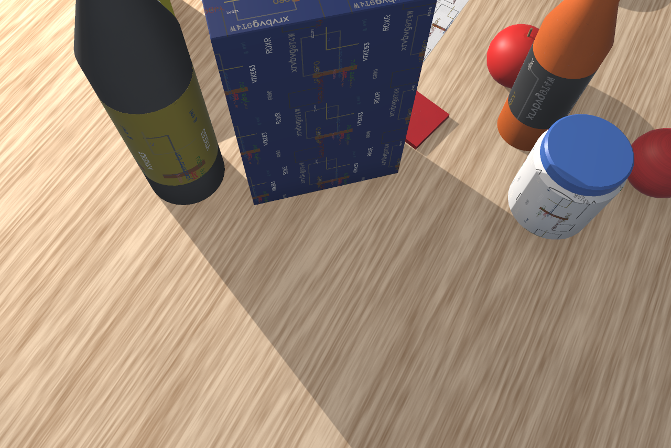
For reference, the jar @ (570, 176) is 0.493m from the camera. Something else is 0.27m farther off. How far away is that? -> It works out to 0.763m.
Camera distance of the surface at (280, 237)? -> It's 0.584m away.
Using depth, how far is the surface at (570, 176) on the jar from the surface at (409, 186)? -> It comes to 0.173m.
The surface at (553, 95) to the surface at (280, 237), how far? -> It comes to 0.302m.
